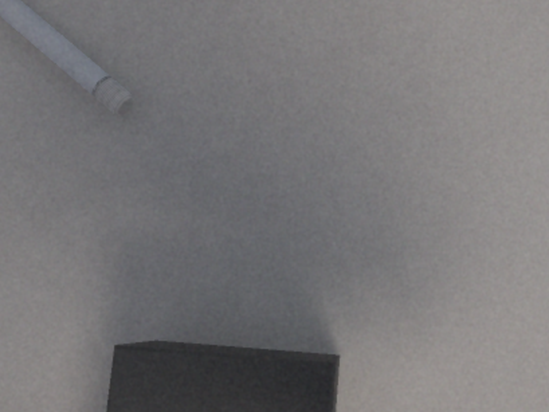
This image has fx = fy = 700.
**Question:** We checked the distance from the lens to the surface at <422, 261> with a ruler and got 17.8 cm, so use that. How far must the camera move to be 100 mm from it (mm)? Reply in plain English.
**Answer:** That comes to 78 mm.

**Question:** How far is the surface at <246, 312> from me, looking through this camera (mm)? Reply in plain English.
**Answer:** The camera is separated from the surface at <246, 312> by 181 mm.

